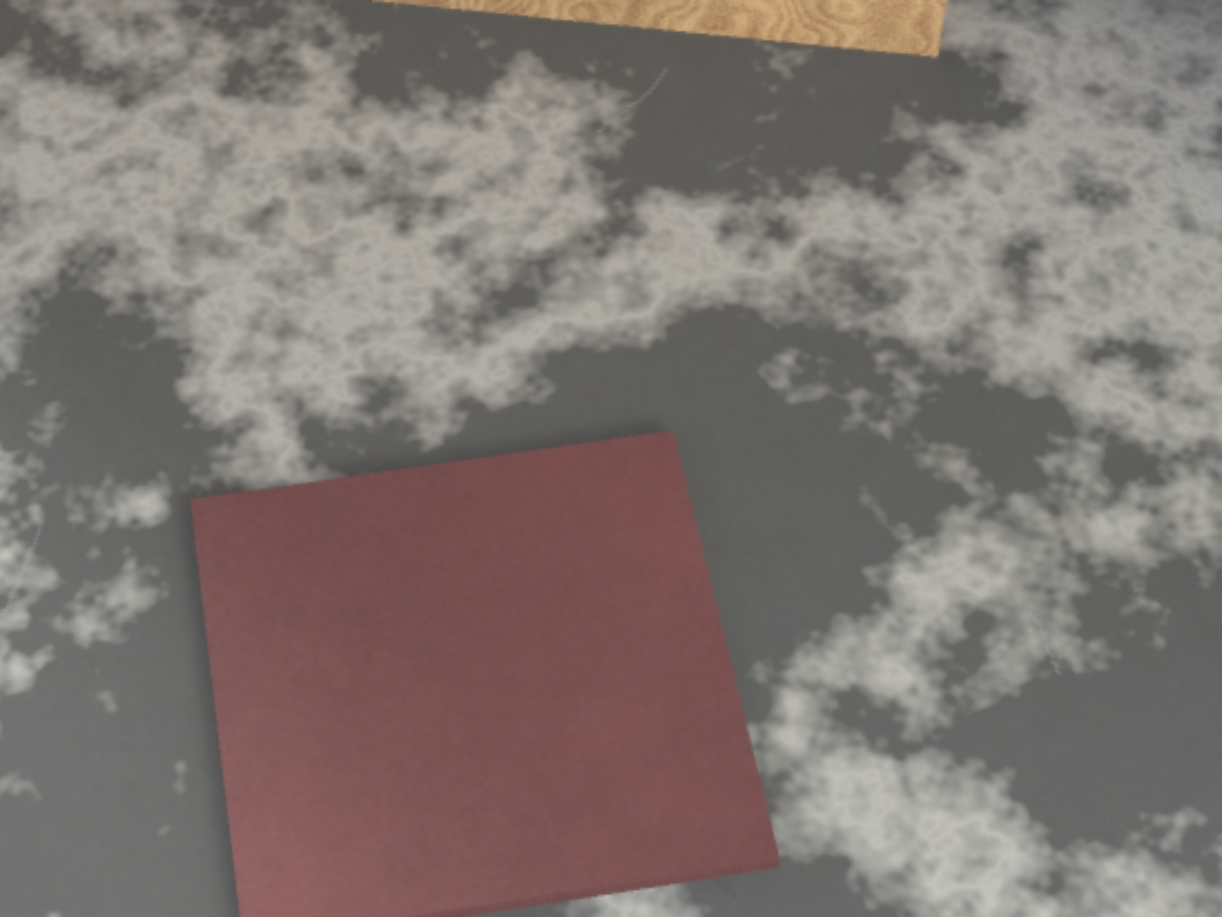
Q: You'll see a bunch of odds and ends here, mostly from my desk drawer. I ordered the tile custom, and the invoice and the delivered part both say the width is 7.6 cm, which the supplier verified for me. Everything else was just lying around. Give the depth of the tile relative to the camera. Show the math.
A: Actual size ≈ 7.6 cm (as stated)
Opposite edges: (217, 725), (729, 652)
Size in pixels = √((729 - 217)² + (725 - 652)²) = 517 px
Focal length ≈ 2630 px
Distance from the camera = focal length × actual size / size in pixels = 2630 × 7.6 / 517 = 38.7 cm
